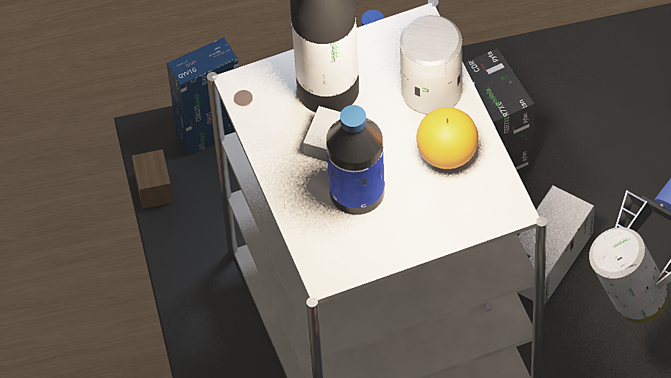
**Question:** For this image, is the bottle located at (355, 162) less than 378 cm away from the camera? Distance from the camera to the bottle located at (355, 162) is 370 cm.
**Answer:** yes

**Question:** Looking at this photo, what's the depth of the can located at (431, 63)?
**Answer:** 377 cm

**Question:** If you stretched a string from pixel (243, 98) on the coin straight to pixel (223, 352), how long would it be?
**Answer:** 43 cm

